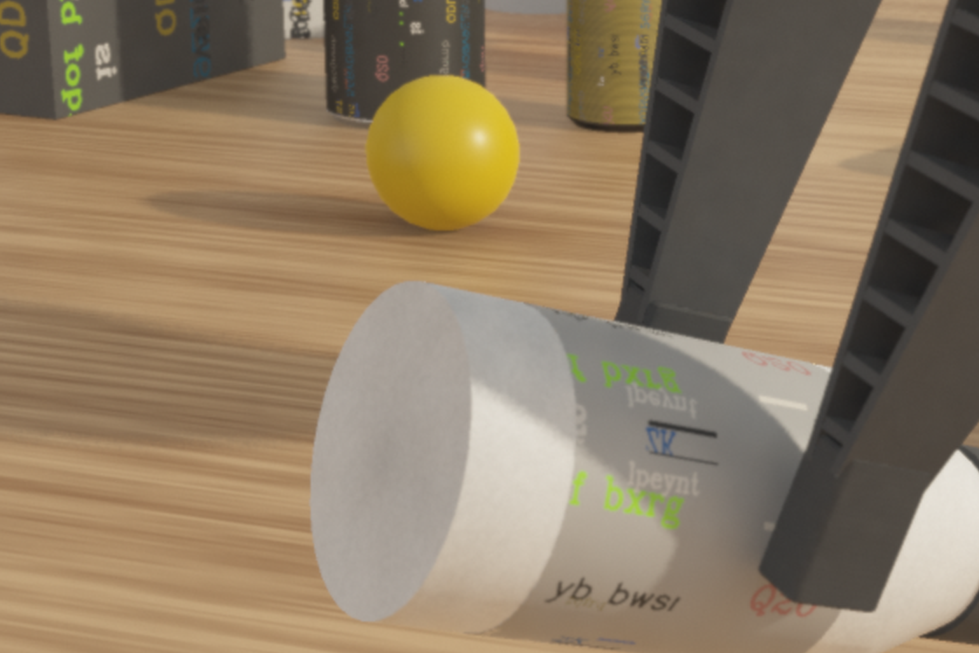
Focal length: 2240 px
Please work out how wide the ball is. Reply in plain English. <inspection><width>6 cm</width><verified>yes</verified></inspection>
Measured across, the ball comes to 6 cm.
